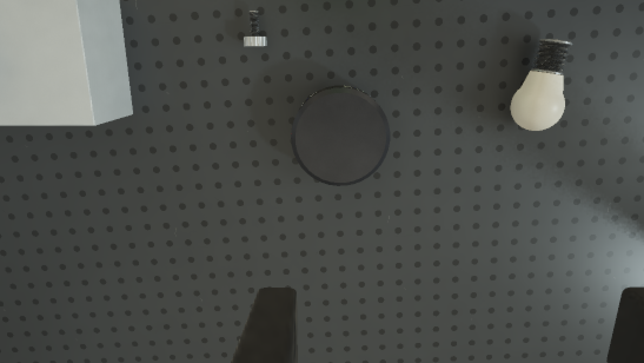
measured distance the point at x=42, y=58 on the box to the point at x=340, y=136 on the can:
23.2 cm.
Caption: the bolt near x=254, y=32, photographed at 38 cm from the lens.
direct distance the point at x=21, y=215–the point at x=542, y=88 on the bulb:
49.3 cm.
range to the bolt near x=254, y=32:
38 cm.
